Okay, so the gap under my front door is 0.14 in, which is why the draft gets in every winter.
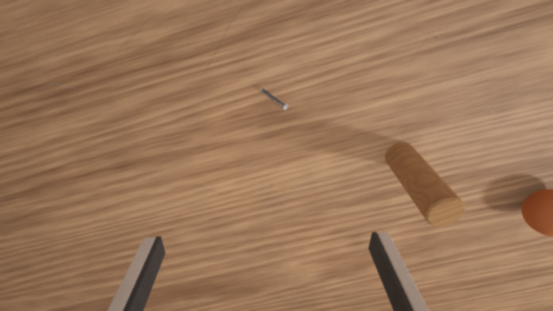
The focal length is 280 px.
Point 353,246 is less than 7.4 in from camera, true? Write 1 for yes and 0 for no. 0
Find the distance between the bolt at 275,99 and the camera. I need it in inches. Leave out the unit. 8.2
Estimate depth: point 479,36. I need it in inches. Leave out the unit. 7.6
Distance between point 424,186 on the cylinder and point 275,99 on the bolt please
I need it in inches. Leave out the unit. 4.7
